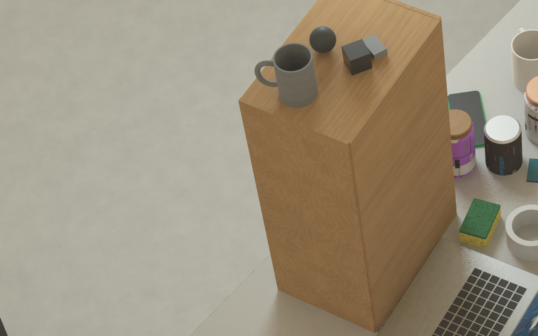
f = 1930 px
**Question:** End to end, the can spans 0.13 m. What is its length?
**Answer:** 0.13 m

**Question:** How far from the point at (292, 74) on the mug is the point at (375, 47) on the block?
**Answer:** About 0.2 m

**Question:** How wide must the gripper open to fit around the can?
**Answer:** About 0.08 m

